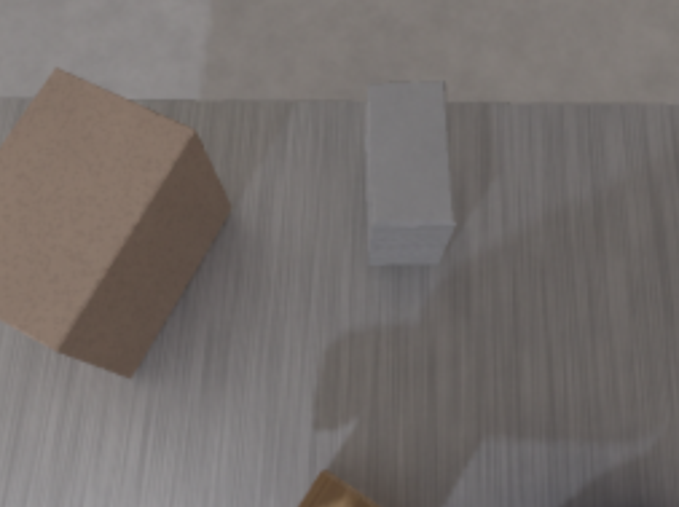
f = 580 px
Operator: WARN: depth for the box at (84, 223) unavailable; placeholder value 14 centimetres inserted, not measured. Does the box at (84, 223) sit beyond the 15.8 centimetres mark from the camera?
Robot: Yes
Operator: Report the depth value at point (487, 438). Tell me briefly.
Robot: The distance between the lens and point (487, 438) is 23.1 centimetres.
